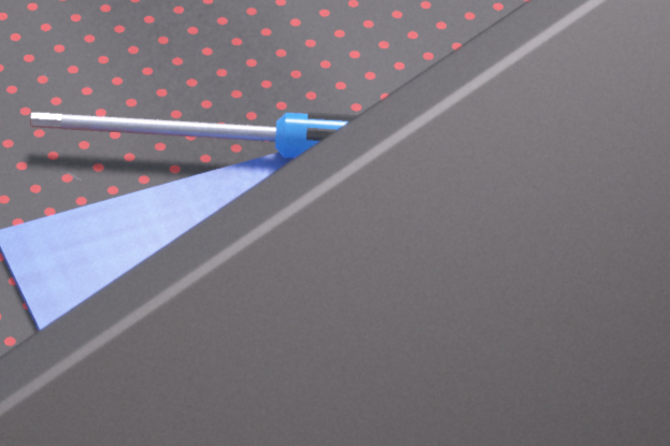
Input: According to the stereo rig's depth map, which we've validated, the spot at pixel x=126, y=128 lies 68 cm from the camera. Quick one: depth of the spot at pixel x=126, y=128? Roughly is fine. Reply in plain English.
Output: Based on your figure, 68 cm.
